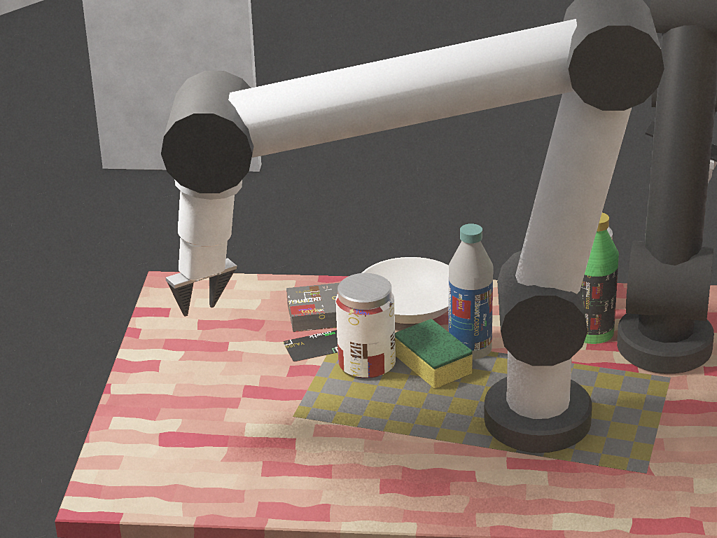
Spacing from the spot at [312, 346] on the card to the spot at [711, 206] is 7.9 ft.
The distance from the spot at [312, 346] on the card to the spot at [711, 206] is 7.9 ft.
